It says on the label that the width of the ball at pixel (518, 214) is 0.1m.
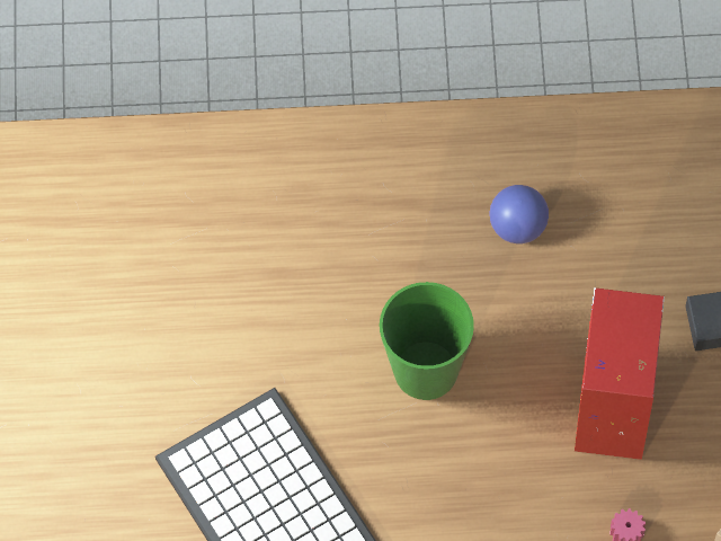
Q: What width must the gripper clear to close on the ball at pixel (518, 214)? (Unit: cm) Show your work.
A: True size = 10.0 cm (your figure)
So the width is 10.0 cm.
